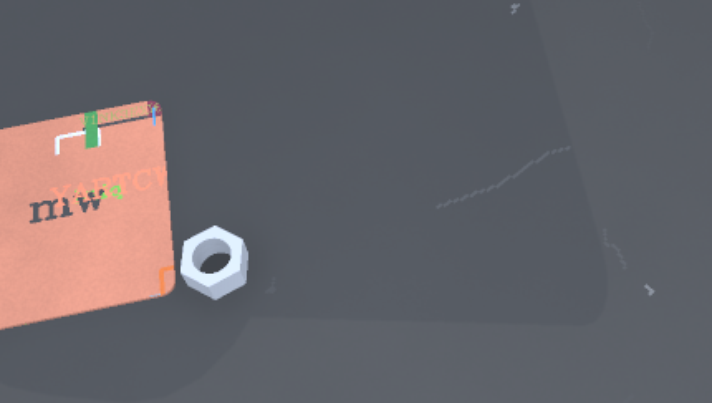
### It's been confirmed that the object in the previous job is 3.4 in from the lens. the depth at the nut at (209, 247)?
Approx. 7.6 in.

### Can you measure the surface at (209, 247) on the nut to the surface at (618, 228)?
Approx. 3.5 in.

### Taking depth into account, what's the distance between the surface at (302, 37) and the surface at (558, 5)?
Approx. 2.6 in.

